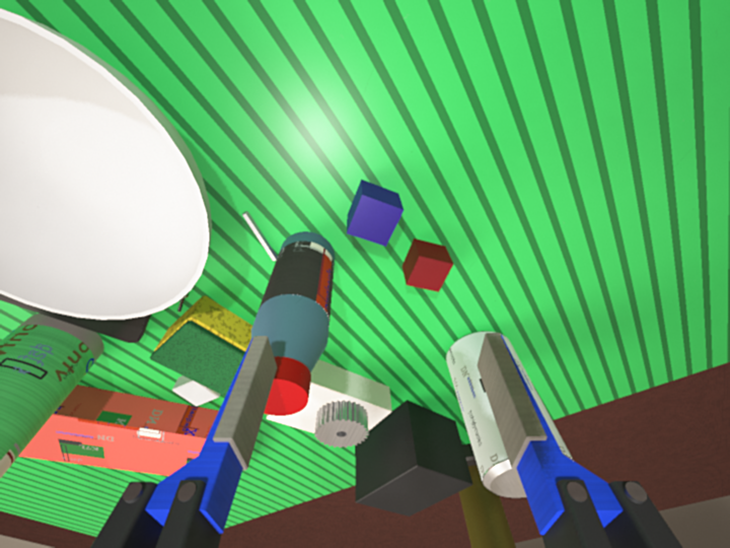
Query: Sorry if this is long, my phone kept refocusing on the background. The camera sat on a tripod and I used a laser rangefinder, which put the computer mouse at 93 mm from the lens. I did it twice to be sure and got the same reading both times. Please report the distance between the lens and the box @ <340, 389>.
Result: Roughly 319 mm
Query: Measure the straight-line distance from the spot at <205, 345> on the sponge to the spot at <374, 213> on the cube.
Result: Roughly 176 mm
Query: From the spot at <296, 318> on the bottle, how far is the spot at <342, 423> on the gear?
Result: Roughly 184 mm
